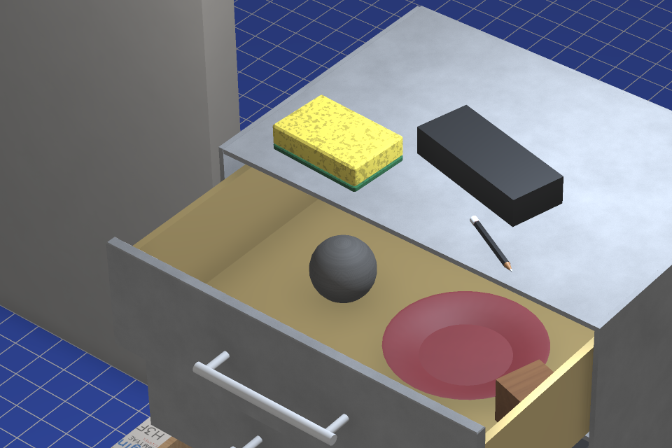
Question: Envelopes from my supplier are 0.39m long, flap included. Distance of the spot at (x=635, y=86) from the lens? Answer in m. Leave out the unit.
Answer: 5.06

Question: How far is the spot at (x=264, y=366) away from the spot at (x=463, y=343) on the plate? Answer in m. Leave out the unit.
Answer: 0.23

